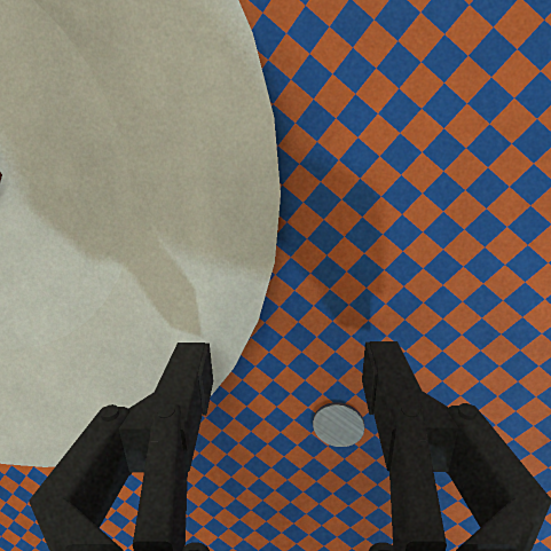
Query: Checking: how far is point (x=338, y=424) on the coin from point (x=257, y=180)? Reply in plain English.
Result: Looks like 10.6 cm.
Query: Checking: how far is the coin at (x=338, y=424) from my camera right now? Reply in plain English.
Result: Its depth is about 18.6 cm.
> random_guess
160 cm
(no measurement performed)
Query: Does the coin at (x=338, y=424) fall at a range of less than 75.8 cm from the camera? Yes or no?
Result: yes
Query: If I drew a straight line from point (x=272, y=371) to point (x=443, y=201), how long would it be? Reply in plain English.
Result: I'd say 9.3 cm.
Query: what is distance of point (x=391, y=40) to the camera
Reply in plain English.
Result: Estimated at 13.4 cm.
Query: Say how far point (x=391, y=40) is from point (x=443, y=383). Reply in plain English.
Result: I'd say 12.1 cm.
